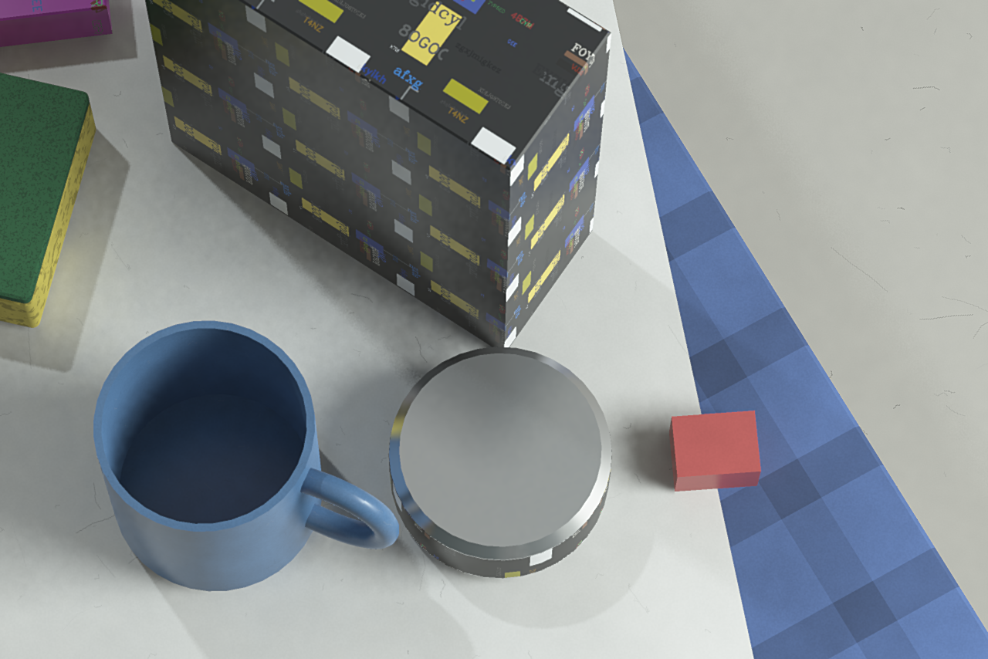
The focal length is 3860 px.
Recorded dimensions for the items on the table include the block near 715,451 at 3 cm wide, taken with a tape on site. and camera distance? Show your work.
Real span = 3.0 cm, as given
Endpoints: (670, 454), (758, 448)
Apparent span = sqrt((758 - 670)^2 + (454 - 448)^2) = 88 px
Depth = focal length * real span / apparent span = 3860 * 3.0 / 88 = 131.6 cm
